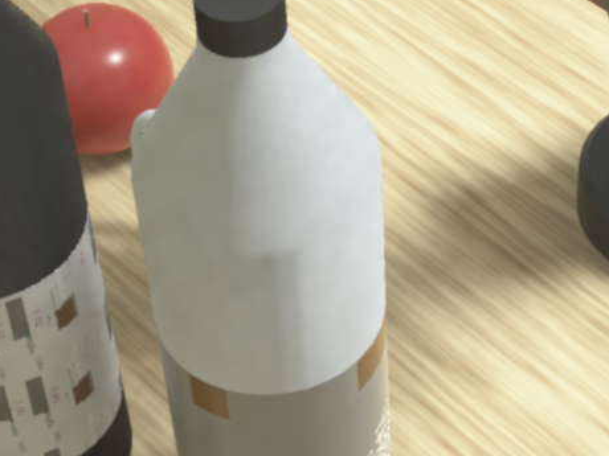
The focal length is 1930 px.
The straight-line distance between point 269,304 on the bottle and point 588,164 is 12 inches.
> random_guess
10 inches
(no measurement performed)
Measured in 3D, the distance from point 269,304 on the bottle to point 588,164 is 12 inches.
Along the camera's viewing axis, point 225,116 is 25 inches out.
